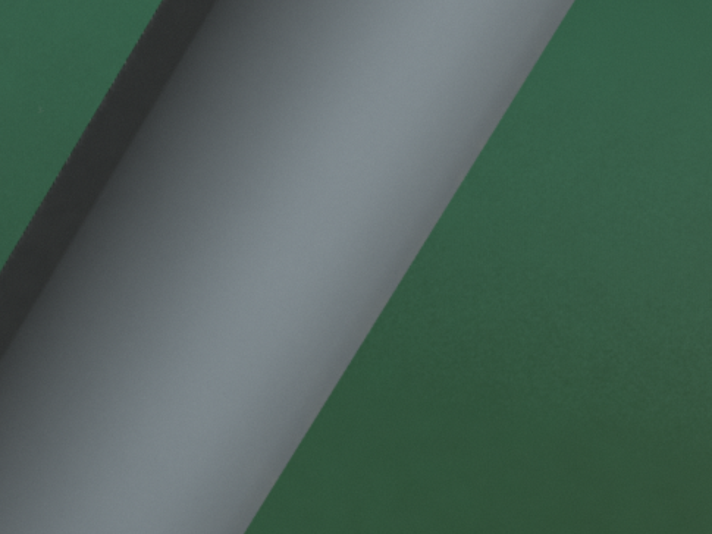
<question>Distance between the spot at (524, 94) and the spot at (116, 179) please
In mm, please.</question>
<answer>1172</answer>
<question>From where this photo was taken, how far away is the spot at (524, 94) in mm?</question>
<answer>1733</answer>
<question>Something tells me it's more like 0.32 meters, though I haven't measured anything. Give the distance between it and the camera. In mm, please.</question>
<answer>1733</answer>
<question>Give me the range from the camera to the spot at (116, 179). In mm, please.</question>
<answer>566</answer>
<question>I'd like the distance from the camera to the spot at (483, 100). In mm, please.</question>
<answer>566</answer>
